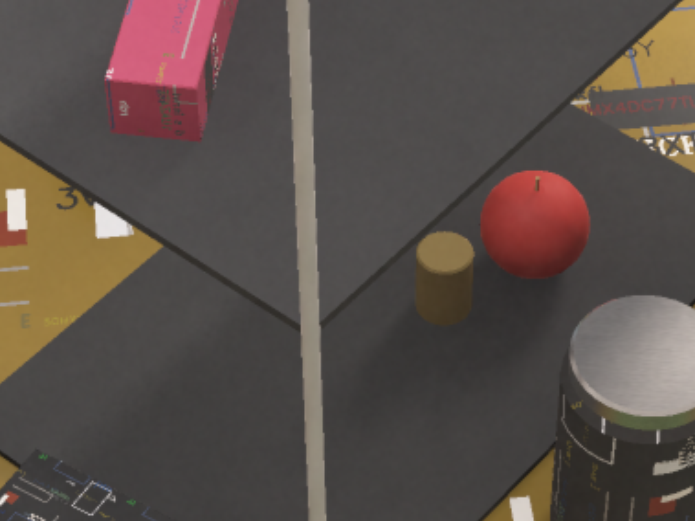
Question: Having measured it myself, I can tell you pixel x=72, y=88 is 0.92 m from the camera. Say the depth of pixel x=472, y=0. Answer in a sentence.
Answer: Relative to the camera, pixel x=472, y=0 sits at a depth of 0.95 m.

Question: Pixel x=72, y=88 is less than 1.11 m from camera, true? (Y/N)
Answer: Y.

